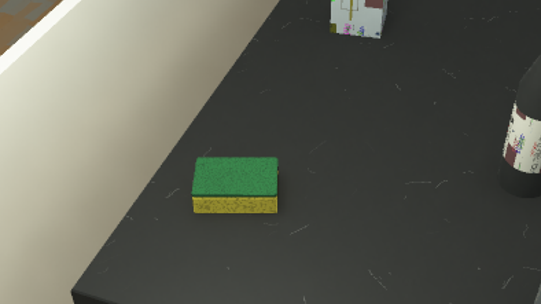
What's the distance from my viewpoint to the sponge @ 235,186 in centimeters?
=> 87.6 centimeters
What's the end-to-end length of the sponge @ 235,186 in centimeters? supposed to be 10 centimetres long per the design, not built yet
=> 9.6 centimeters
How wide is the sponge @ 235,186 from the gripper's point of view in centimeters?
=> 6.5 centimeters
